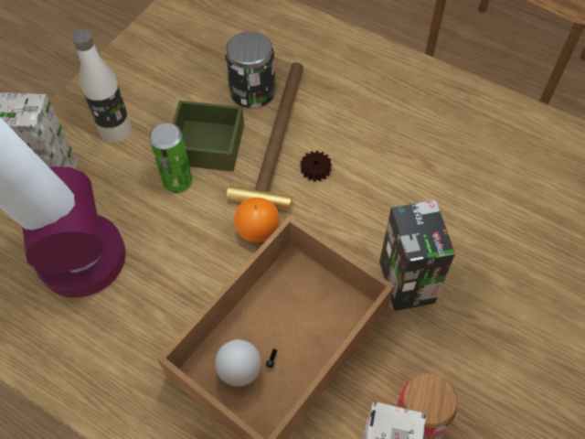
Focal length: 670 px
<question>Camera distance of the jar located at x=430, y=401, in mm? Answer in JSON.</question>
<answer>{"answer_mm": 876}</answer>
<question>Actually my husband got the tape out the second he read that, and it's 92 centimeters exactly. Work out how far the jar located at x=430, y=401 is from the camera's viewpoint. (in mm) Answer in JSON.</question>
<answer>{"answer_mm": 920}</answer>
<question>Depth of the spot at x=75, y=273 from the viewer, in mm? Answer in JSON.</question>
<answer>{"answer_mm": 1117}</answer>
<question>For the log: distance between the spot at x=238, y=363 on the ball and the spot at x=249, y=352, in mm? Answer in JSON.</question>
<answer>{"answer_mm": 25}</answer>
